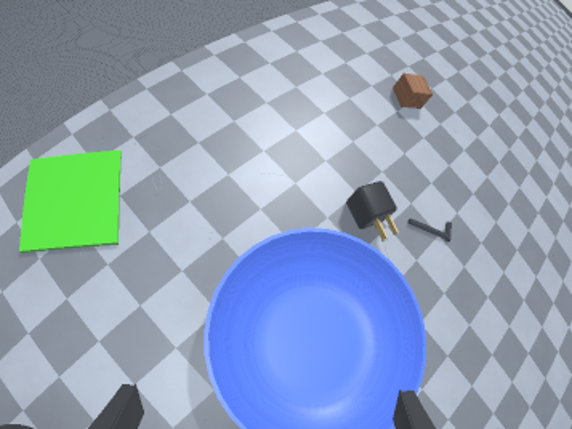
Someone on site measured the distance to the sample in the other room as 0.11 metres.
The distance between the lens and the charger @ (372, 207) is 0.312 metres.
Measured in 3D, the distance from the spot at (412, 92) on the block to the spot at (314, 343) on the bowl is 0.286 metres.
